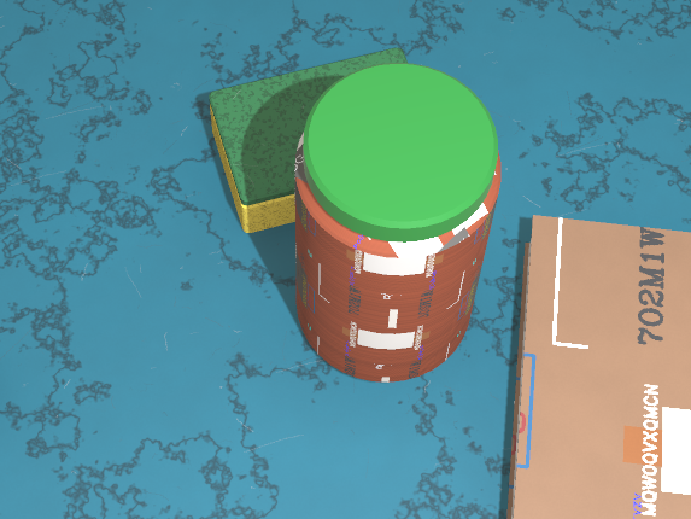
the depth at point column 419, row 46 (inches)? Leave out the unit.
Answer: 31.2
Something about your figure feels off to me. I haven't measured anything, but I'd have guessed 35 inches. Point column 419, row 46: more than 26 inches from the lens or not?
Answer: Yes.
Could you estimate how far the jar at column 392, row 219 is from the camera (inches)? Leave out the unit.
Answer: 22.5
